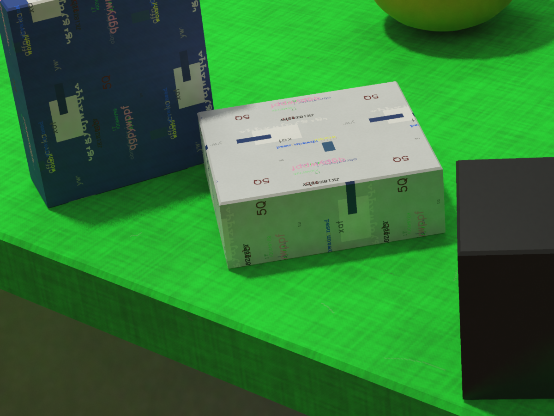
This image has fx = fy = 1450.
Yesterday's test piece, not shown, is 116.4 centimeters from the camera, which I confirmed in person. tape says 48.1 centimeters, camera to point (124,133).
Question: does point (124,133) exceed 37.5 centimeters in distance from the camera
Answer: yes

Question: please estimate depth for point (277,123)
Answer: 46.9 centimeters from the camera.

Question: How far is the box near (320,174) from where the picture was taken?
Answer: 43.8 centimeters.

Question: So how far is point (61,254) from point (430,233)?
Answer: It comes to 11.6 centimeters.

